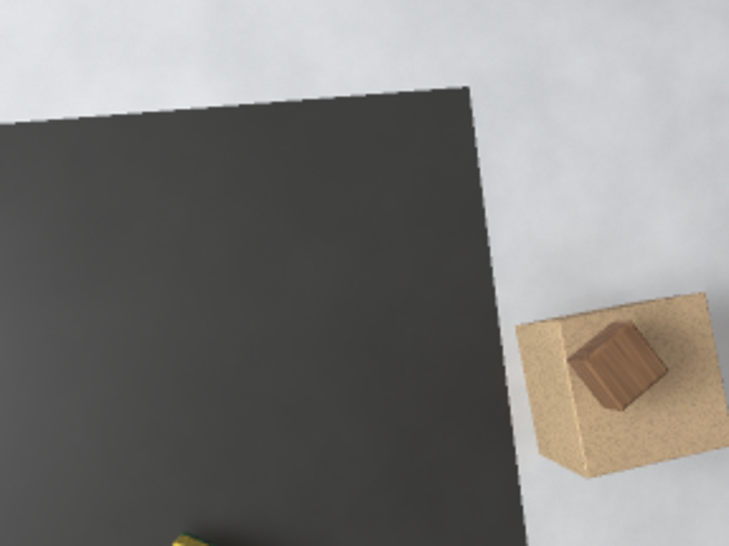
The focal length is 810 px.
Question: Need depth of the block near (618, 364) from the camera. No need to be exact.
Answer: Roughly 31 centimetres.

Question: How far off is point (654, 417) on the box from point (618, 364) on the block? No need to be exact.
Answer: Looks like 4 centimetres.

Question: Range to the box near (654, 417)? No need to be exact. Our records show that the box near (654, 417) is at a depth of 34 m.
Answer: Roughly 34 centimetres. The 34 m figure must have the wrong number or unit.

